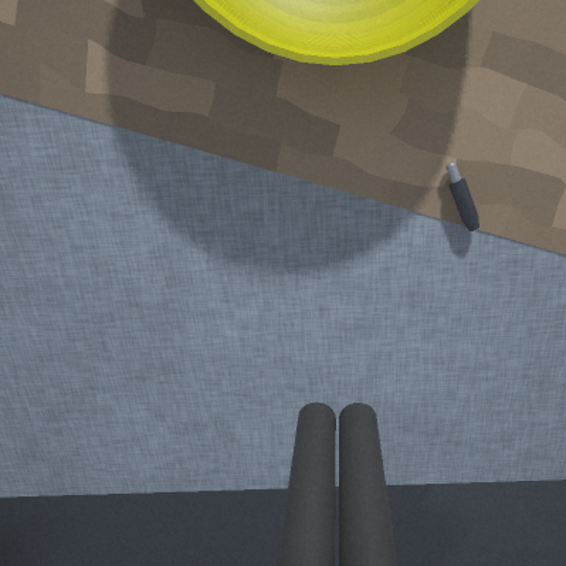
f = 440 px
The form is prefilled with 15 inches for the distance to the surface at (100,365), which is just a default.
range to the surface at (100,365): 12.1 inches
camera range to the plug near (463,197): 9.4 inches
